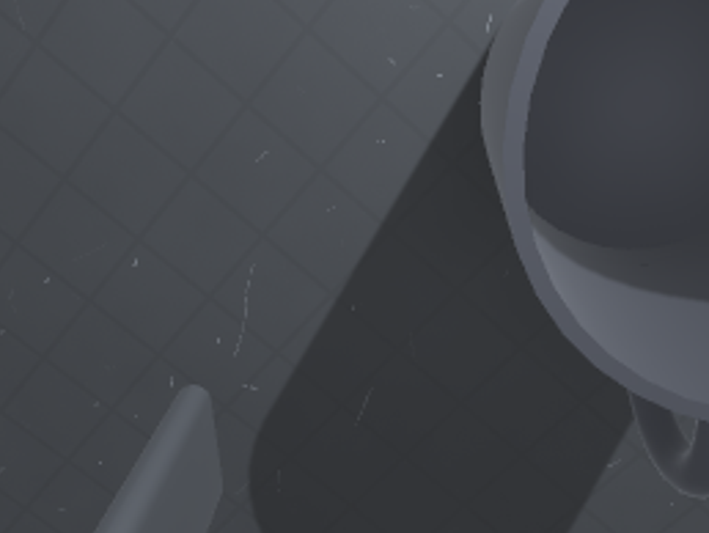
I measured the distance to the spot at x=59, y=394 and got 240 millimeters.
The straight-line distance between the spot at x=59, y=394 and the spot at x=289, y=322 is 86 millimeters.
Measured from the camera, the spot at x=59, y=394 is 240 millimeters away.
